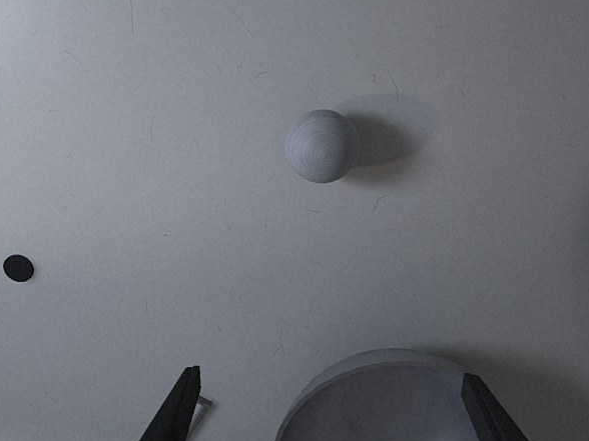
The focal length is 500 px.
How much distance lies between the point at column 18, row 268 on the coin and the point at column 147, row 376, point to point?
0.112 m.
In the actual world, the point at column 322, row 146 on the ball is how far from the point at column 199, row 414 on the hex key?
0.217 m.
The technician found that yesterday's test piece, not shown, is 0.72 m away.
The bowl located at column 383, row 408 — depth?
0.351 m.
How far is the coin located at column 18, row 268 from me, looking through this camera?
0.32 m.
